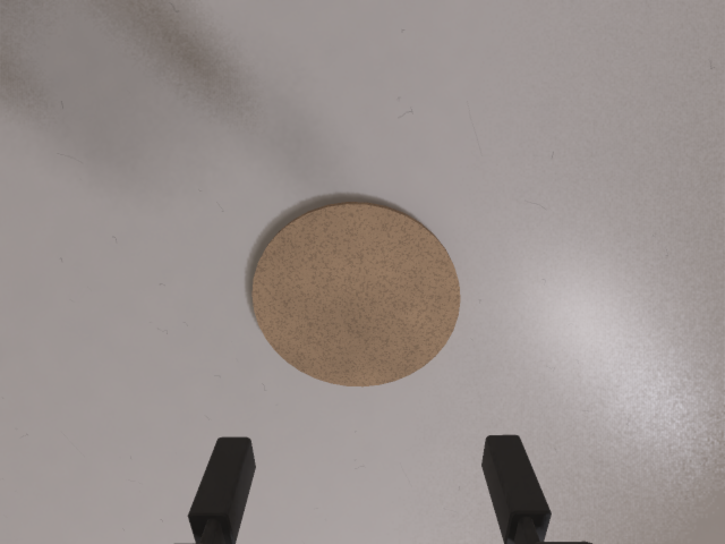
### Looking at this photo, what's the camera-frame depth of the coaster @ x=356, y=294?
0.21 m.

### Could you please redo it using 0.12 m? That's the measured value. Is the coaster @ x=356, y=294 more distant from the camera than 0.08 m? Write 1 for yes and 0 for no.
1

